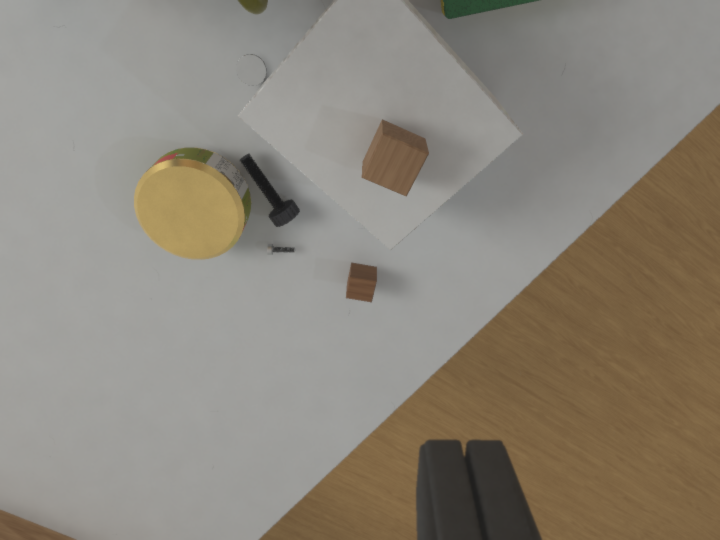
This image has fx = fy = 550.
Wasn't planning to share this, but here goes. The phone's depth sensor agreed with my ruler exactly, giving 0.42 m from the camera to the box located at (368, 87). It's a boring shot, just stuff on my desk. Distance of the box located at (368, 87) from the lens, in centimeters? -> 42
